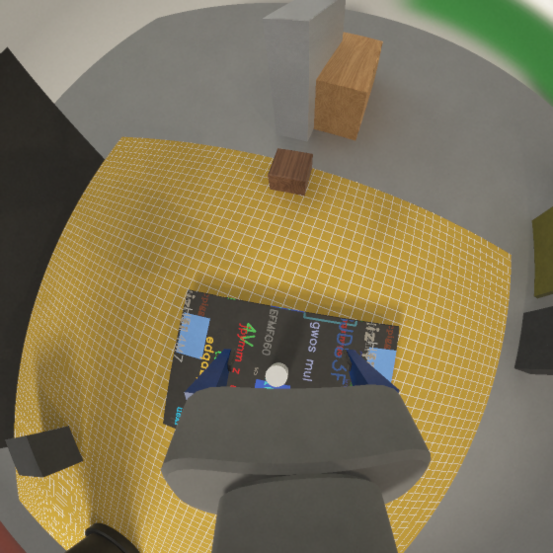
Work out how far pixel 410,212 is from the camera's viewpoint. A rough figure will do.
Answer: 23 centimeters
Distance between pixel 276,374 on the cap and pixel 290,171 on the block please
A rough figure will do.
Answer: 18 centimeters
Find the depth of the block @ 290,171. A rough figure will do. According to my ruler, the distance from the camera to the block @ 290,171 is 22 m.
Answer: 22 m can't be right. It looks like about 22 centimeters.
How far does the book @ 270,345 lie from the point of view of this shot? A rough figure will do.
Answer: 20 centimeters
